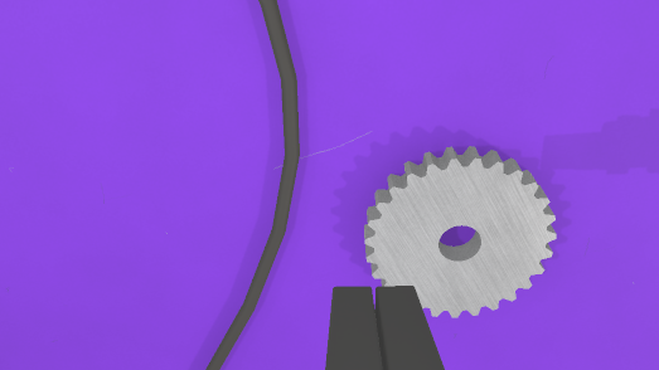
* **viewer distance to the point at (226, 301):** 206 mm
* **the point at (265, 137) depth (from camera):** 178 mm
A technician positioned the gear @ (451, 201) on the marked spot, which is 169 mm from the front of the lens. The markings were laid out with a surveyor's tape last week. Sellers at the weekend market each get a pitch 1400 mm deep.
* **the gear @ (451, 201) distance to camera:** 169 mm
